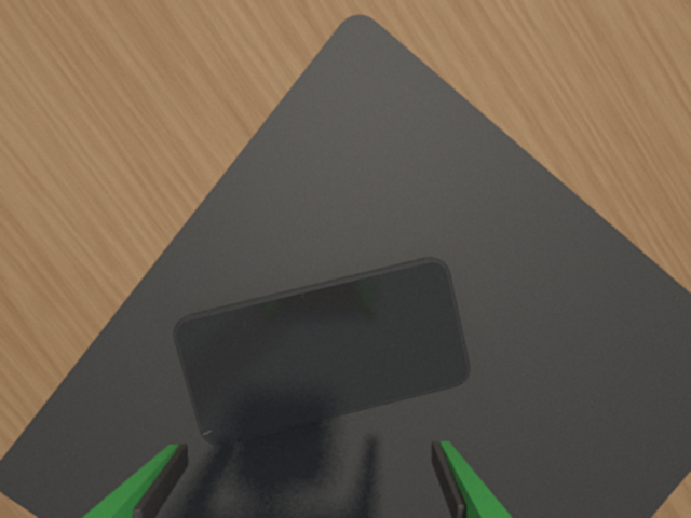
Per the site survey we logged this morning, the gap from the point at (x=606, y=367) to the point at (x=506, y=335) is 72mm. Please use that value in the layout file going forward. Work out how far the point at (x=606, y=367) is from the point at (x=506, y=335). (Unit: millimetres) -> 72mm
